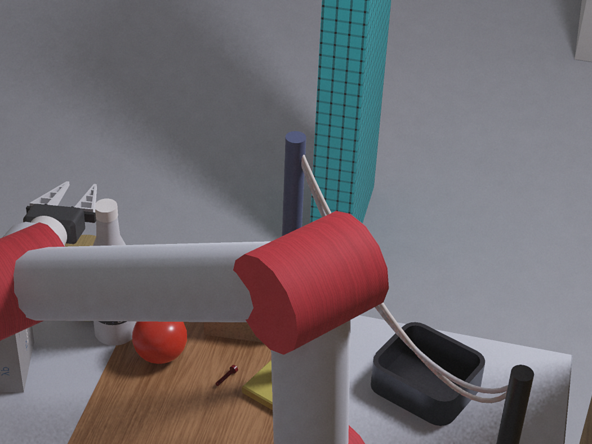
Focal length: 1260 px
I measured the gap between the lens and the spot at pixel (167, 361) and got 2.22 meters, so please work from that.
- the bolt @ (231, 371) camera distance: 2.226 meters
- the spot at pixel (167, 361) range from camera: 2.22 meters
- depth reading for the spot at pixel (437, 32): 5.254 meters
